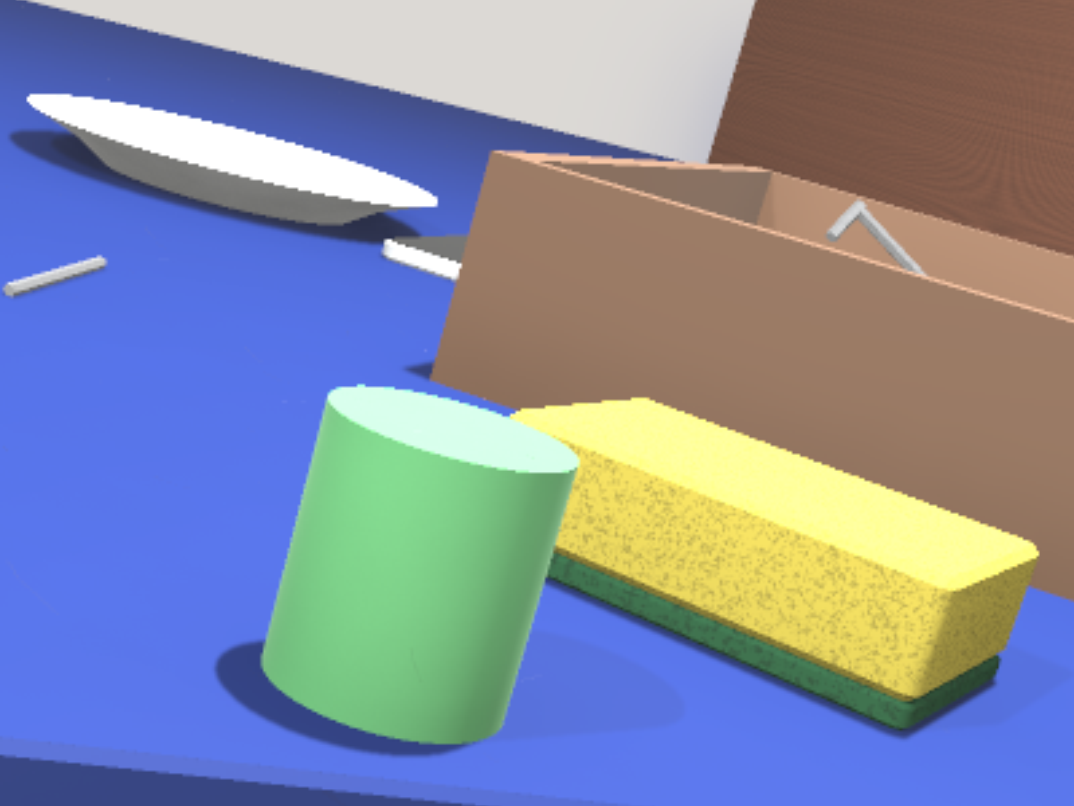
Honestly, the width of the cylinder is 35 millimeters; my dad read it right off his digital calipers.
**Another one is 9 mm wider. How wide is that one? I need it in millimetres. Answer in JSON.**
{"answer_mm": 44}

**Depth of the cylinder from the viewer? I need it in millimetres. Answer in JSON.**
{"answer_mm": 256}

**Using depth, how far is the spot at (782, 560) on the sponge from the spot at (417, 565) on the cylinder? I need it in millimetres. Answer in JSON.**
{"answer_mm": 98}

